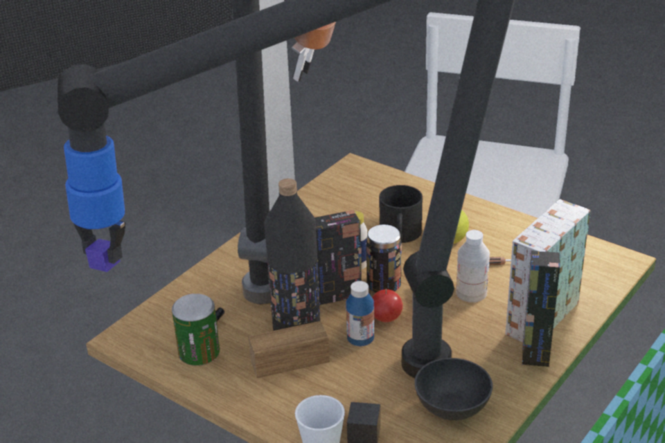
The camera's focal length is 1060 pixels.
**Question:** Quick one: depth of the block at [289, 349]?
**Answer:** The camera is 1.81 m from the block at [289, 349].

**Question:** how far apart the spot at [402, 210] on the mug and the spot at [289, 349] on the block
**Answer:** Estimated: 0.44 m.

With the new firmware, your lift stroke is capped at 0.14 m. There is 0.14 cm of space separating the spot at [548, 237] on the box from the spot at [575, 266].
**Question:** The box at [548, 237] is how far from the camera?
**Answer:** 1.8 m.

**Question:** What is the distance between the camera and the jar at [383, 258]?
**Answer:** Around 1.96 m.

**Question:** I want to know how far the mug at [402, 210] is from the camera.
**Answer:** It's 2.11 m away.

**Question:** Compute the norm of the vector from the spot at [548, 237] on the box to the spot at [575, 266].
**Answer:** About 0.14 m, going by the photo. Is 0.14 cm a typo?

